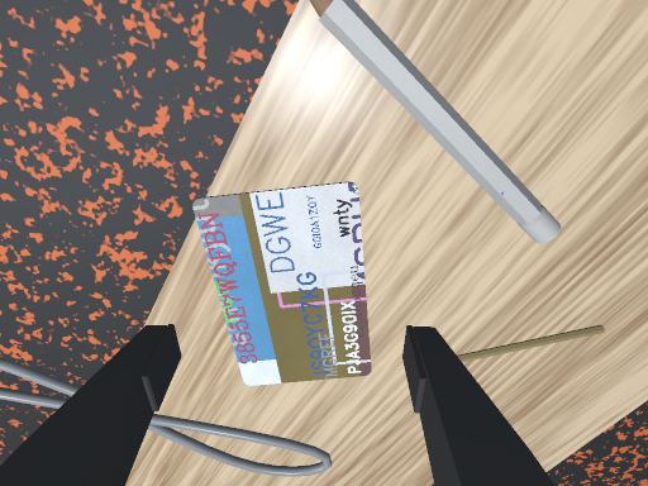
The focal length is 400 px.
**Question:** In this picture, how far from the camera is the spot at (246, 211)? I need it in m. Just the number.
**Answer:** 0.13

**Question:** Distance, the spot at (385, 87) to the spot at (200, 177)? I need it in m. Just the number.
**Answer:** 0.063

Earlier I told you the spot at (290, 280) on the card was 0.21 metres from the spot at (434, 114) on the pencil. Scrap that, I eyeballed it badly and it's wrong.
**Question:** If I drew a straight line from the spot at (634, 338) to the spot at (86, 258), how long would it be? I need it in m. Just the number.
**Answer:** 0.212

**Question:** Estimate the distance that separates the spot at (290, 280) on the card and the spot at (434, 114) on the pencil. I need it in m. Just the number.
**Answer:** 0.073

